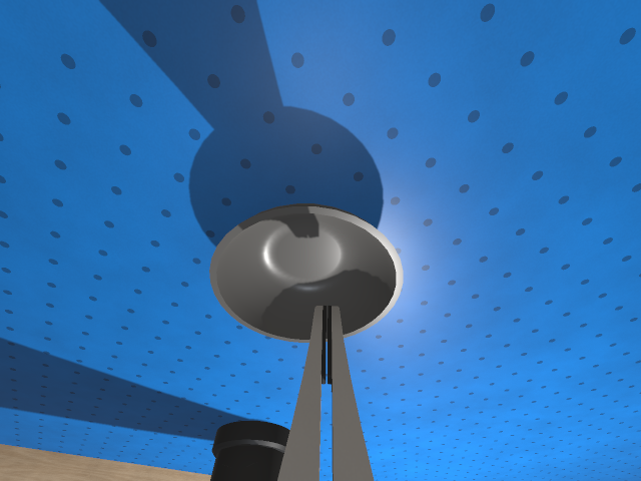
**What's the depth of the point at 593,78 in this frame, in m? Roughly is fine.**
Approximately 0.1 m.

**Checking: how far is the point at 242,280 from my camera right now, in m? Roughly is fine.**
Roughly 0.14 m from the viewpoint.

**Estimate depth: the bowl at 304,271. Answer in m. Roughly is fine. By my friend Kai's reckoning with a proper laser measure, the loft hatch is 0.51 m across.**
About 0.15 m.

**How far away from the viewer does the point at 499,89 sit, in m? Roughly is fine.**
The camera is 0.1 m from the point at 499,89.

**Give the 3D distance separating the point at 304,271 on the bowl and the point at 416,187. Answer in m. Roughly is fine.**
Around 0.07 m, point to point.

